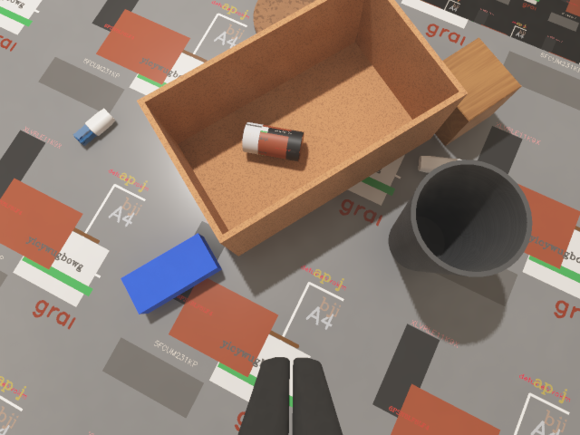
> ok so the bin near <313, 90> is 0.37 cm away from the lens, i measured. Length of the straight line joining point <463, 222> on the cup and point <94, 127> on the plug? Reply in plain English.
About 0.326 metres.
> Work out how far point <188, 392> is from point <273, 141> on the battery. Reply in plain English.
Roughly 0.218 metres in a straight line.
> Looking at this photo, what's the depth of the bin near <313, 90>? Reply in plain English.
About 0.37 metres, going by the photo. Is 0.37 cm a typo?
